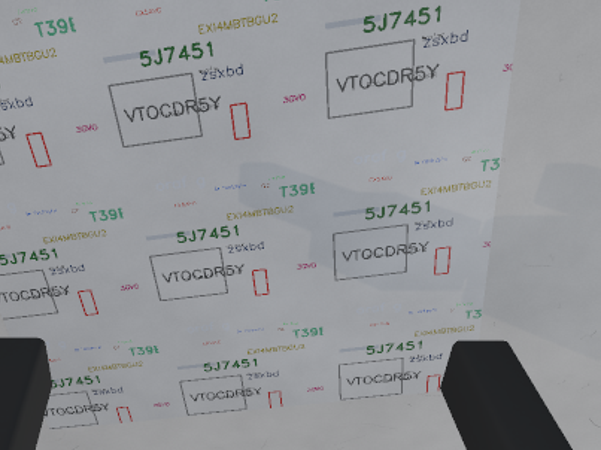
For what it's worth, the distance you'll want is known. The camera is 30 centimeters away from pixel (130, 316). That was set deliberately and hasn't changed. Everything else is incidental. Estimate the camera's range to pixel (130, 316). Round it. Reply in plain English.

The stated value is 30 centimeters.

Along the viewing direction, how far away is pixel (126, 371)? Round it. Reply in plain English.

That's 32 centimeters.

